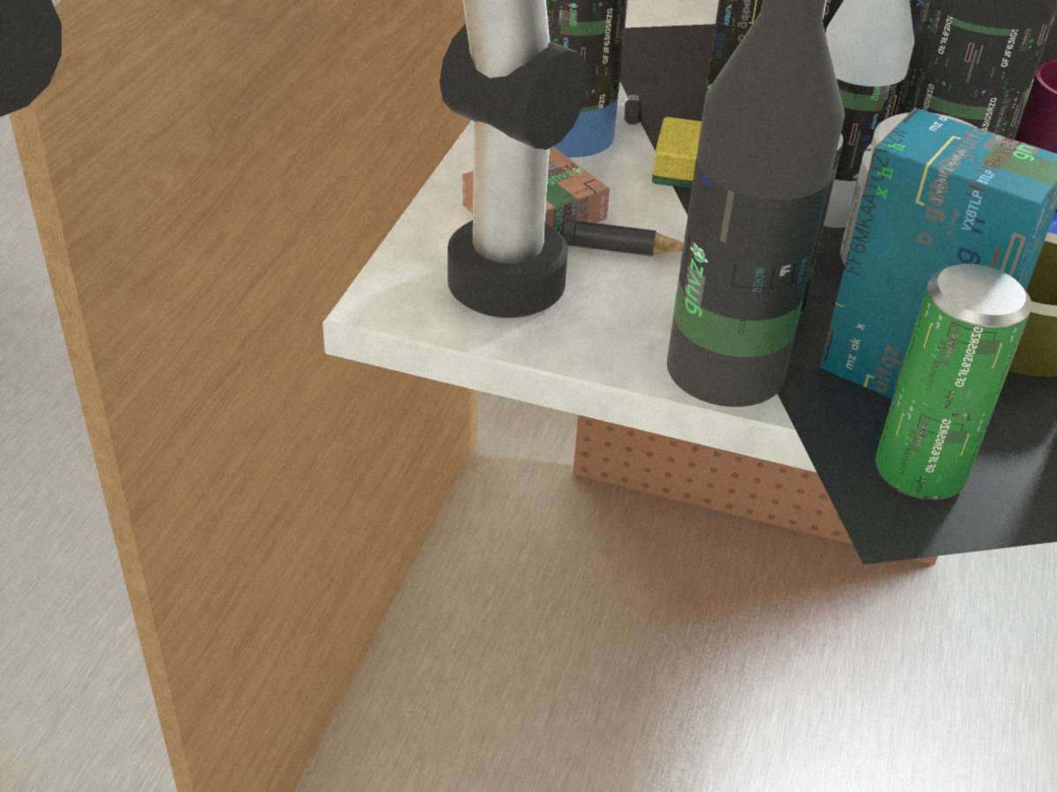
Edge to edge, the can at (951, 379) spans 0.05 m.
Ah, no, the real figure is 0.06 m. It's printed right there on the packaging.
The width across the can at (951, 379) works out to 0.06 m.
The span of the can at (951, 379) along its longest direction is 0.16 m.
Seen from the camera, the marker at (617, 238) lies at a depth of 1.05 m.
